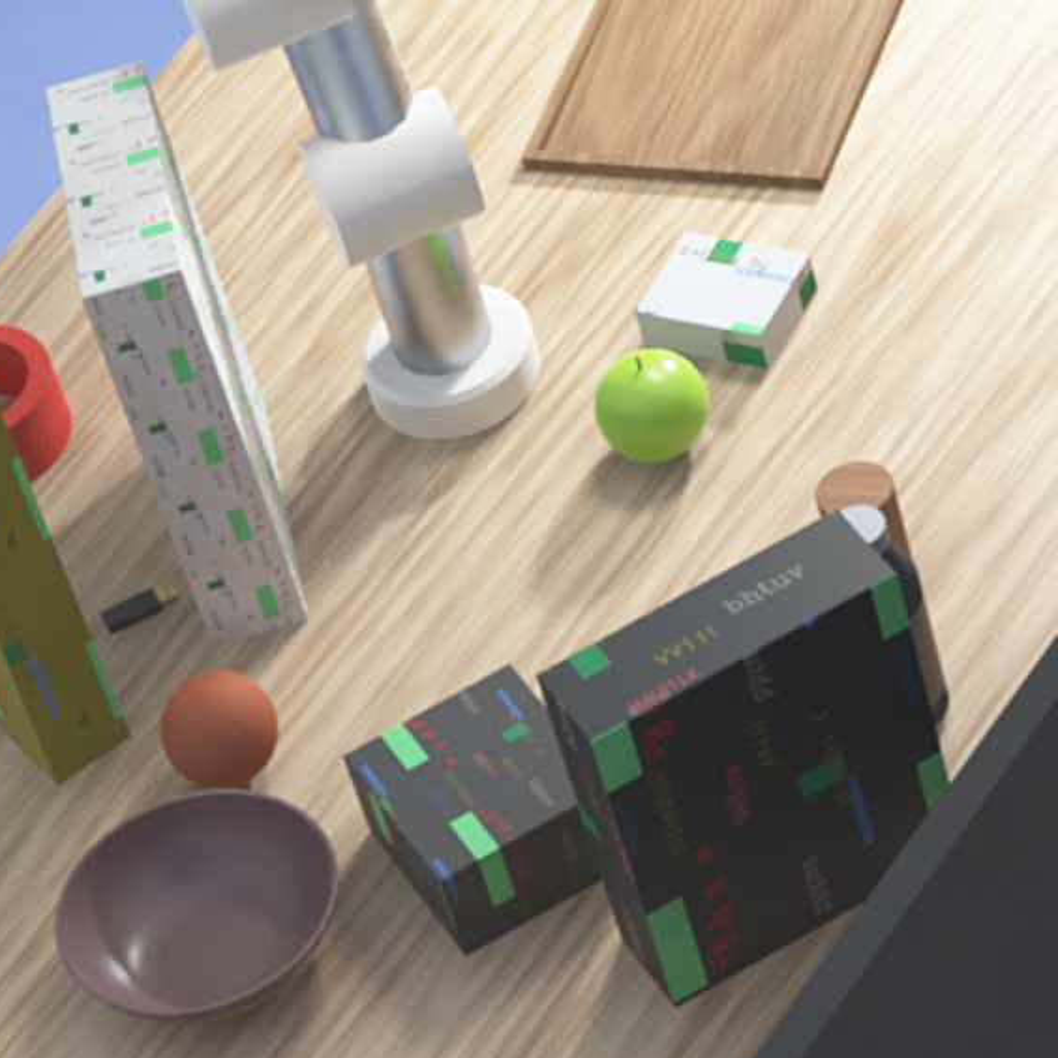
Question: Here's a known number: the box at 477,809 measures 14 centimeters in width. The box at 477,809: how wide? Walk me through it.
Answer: Physical span = 14.0 cm (given)
So the width is 14.0 cm.
